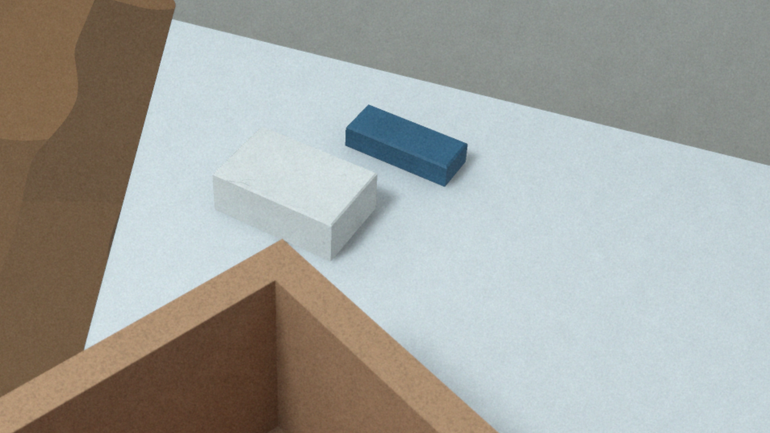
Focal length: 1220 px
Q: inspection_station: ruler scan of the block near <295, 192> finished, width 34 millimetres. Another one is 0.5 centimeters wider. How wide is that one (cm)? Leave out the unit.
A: 3.9
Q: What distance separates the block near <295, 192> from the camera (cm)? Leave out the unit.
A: 41.2
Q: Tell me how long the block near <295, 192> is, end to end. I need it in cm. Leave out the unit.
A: 5.2
